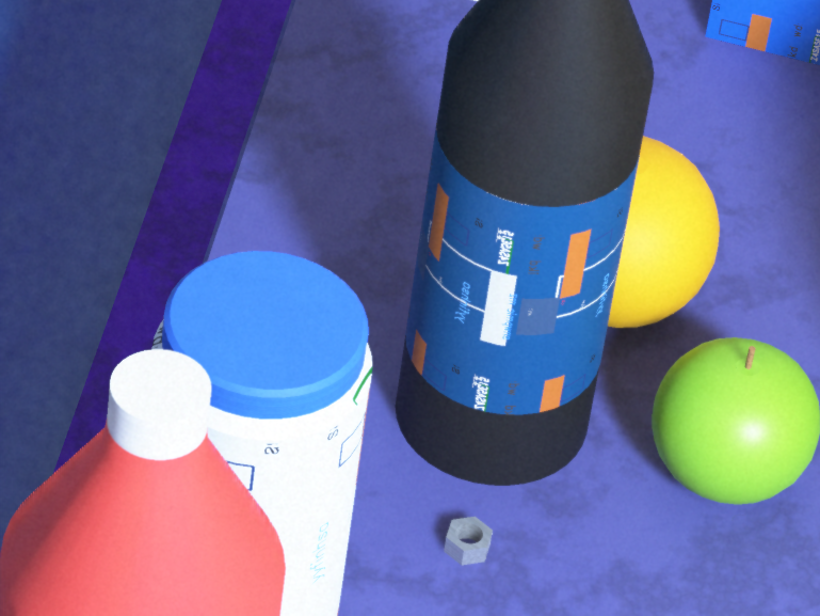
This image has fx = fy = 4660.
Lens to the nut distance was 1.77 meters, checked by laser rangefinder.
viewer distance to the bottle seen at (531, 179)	1.68 meters.
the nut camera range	1.77 meters.
